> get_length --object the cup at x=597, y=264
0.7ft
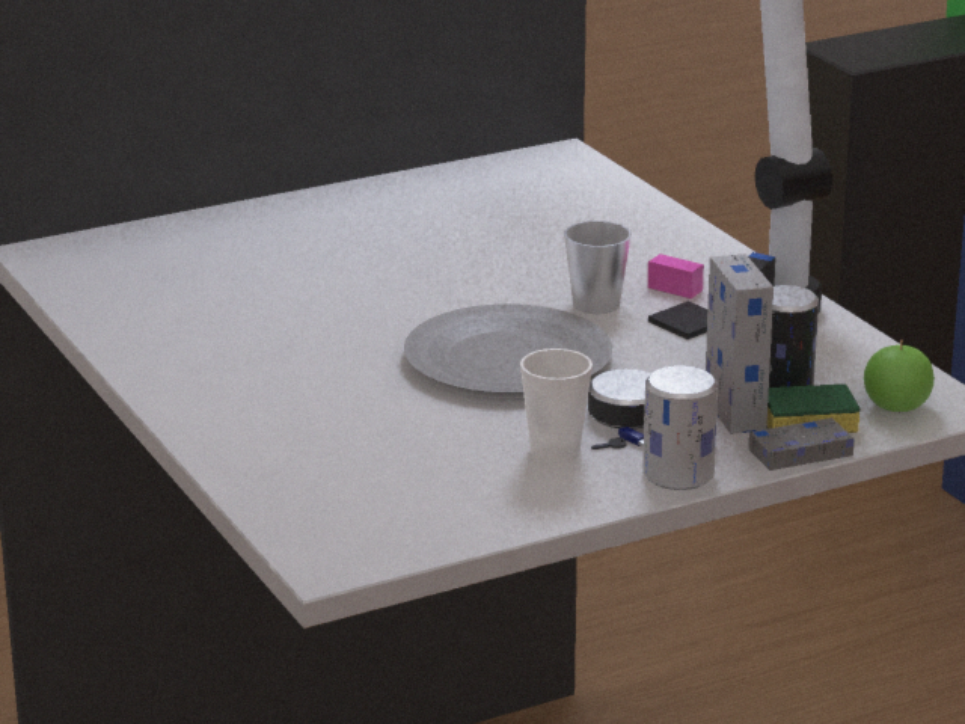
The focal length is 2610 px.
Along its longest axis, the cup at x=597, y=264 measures 0.7ft.
